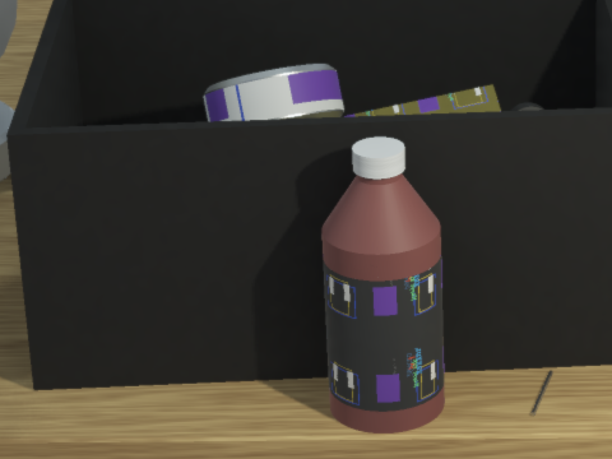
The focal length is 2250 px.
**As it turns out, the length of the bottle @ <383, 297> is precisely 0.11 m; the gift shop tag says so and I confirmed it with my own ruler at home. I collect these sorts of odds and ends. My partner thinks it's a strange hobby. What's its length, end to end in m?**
0.11 m.

